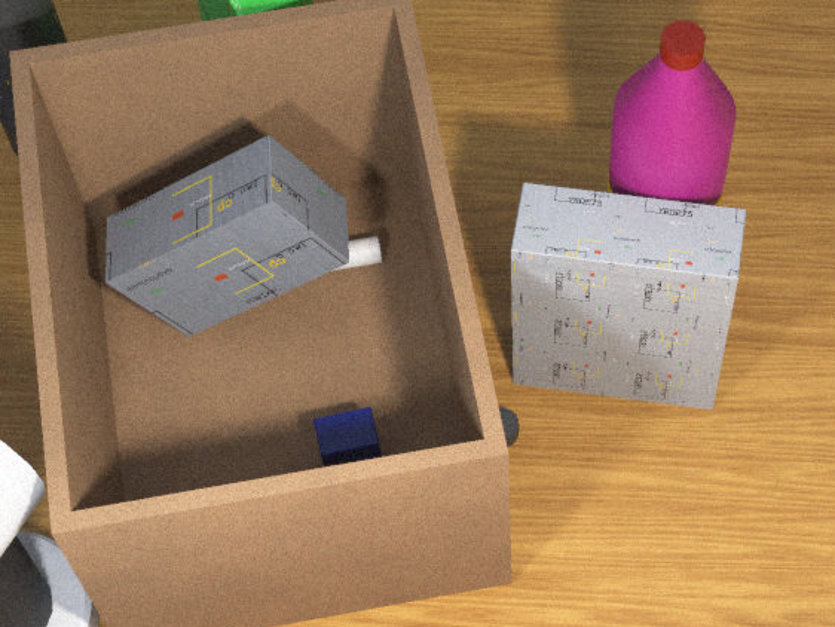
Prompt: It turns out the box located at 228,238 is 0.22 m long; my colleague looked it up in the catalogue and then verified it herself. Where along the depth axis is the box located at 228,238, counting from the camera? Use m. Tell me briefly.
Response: 1.59 m from the camera.

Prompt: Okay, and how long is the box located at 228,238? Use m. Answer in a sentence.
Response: It's 0.22 m long.

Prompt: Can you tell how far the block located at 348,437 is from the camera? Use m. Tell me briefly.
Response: Depth: 1.62 m.

